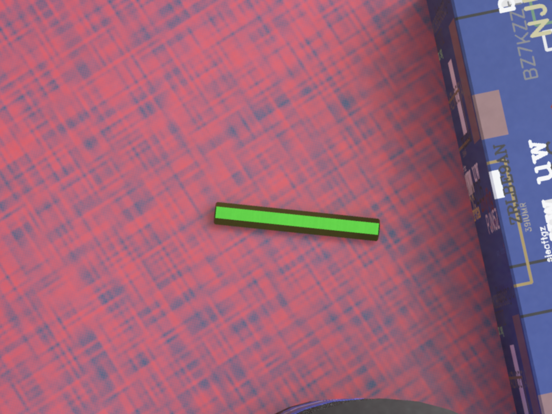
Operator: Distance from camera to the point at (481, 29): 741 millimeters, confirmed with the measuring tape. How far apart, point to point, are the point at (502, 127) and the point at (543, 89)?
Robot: 21 millimeters
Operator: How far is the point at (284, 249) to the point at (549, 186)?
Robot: 120 millimeters
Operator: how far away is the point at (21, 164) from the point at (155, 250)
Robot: 65 millimeters
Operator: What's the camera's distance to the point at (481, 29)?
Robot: 741 millimeters
